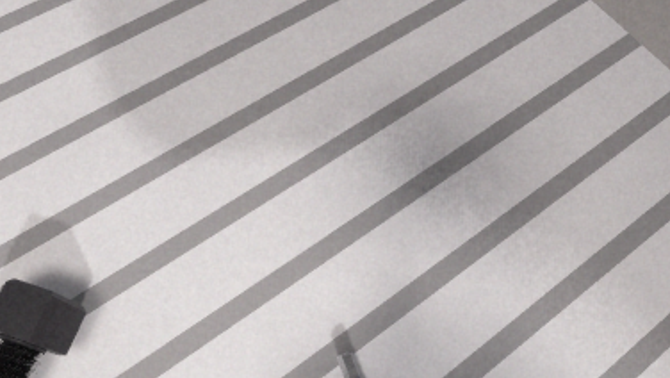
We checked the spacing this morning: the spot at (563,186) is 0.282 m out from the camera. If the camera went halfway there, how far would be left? 0.141 m
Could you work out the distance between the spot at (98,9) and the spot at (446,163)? approximately 0.198 m
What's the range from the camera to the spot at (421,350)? approximately 0.24 m
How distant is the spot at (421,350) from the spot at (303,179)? approximately 0.093 m
